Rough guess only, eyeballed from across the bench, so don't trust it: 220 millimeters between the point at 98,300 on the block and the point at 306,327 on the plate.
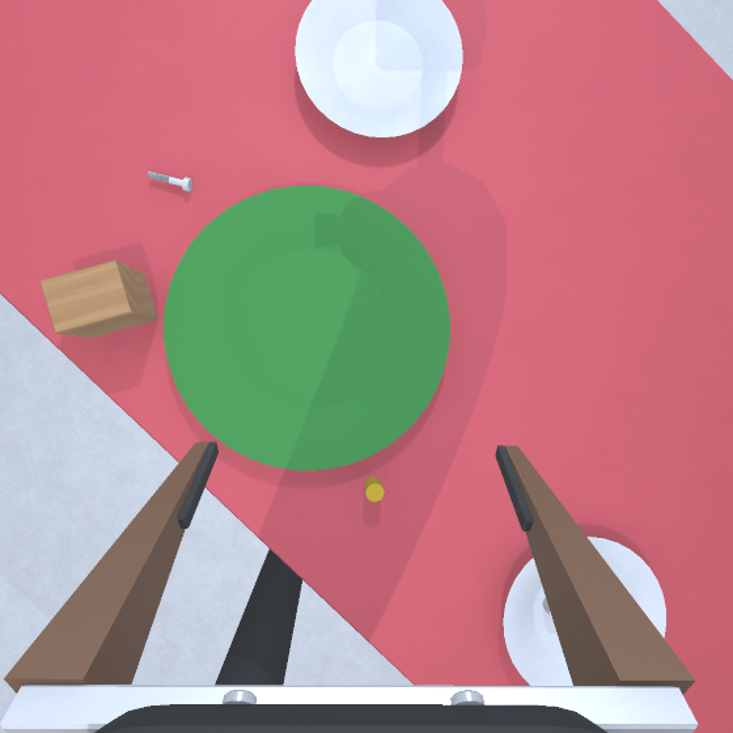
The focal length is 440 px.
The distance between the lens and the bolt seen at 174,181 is 388 millimeters.
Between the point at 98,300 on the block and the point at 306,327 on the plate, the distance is 165 millimeters.
